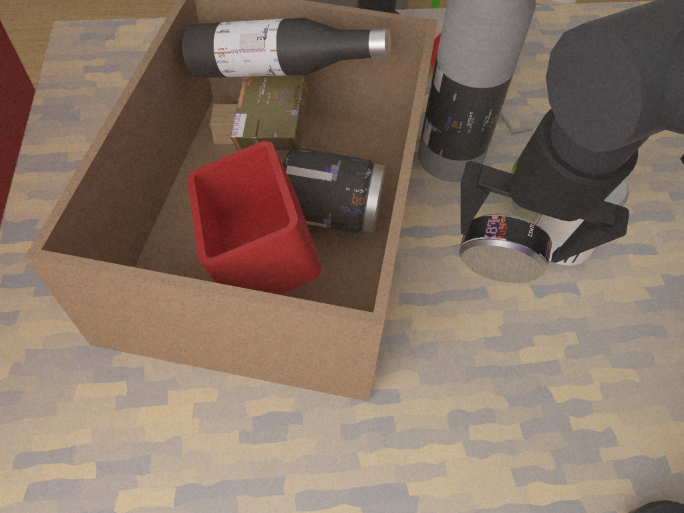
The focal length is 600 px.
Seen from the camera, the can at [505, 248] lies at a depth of 55 centimeters.
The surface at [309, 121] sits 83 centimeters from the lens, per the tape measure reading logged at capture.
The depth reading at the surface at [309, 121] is 83 centimeters.
